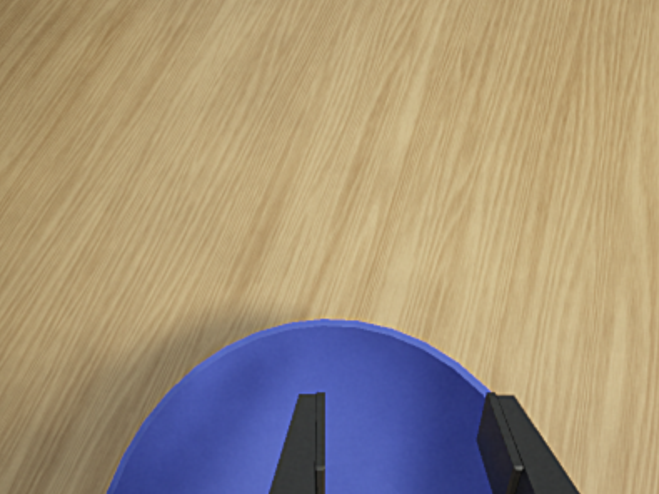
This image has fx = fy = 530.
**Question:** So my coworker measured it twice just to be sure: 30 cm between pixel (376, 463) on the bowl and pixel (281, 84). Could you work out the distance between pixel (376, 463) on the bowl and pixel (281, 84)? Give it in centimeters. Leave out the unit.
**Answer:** 30

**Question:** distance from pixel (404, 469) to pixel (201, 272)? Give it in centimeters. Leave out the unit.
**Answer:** 18.4

